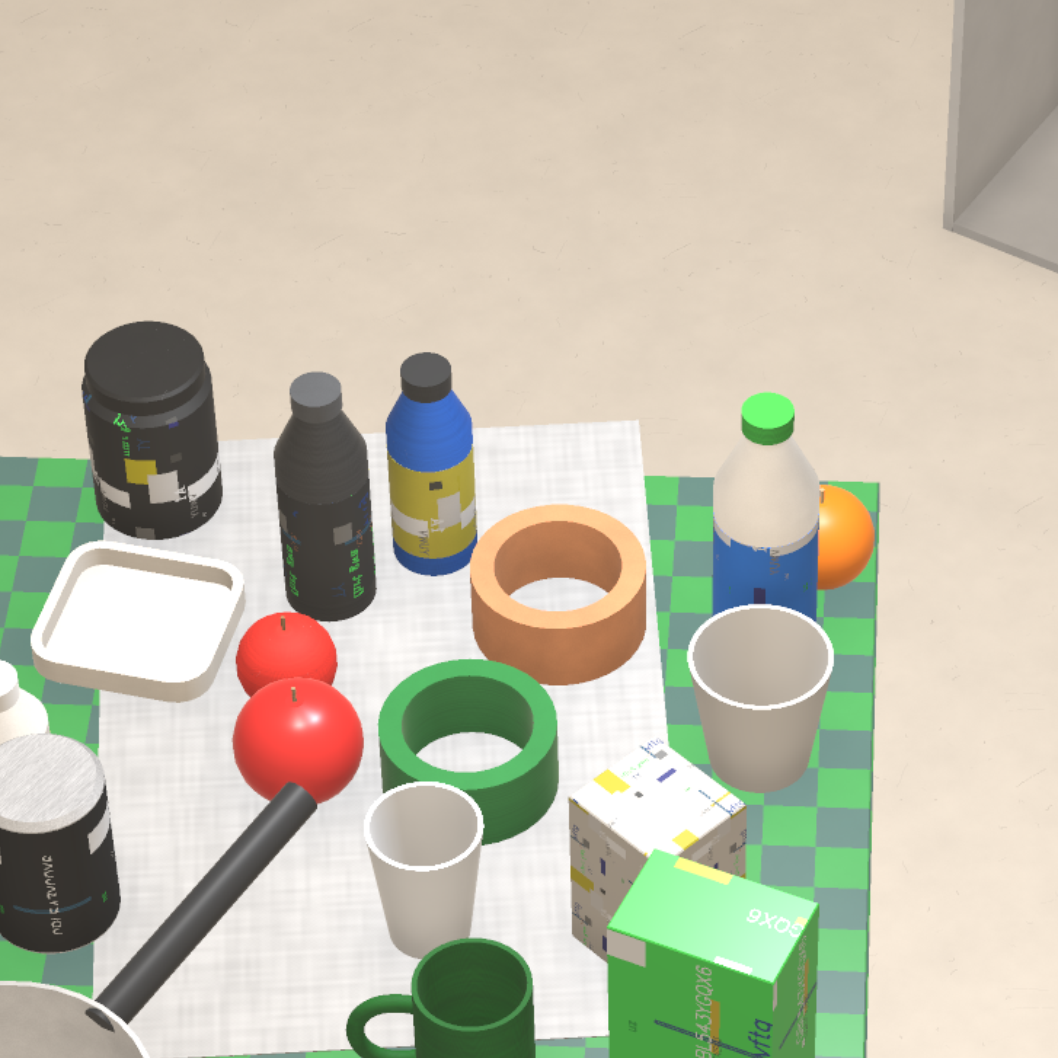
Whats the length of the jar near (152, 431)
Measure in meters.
0.13 metres
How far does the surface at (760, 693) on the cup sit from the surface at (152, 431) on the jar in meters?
0.4 metres
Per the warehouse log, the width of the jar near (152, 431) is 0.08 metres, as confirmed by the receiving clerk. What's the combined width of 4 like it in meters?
0.32 metres
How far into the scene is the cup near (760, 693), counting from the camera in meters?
2.85 metres
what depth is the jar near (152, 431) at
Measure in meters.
2.91 metres
